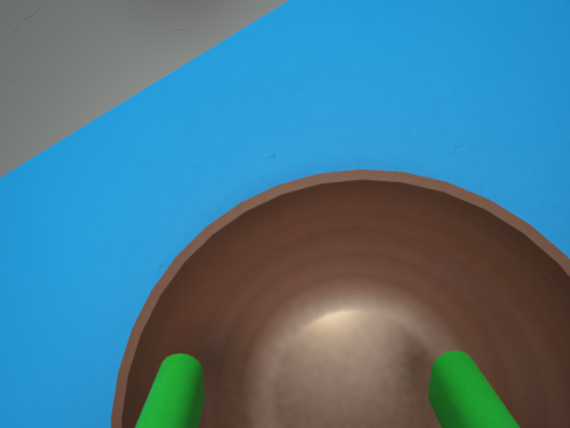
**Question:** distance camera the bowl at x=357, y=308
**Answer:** About 13.8 cm.

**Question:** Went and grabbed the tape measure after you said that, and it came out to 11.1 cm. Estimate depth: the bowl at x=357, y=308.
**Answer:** That's 11.1 cm.

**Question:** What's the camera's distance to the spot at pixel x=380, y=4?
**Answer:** The depth is 12.9 cm.

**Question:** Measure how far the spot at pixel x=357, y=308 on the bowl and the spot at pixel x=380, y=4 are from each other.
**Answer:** Straight line: 9.6 cm.

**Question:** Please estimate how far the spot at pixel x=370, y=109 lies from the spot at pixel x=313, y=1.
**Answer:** Straight line: 4.2 cm.

